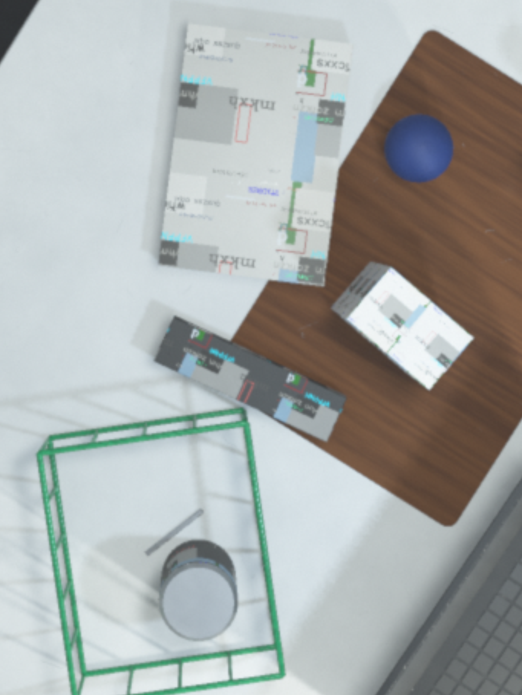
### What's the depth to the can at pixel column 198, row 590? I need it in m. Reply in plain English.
The distance between the lens and the can at pixel column 198, row 590 is 1.43 m.

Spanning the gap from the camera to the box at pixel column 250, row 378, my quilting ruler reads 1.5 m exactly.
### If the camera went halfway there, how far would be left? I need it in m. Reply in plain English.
That would be 0.75 m.

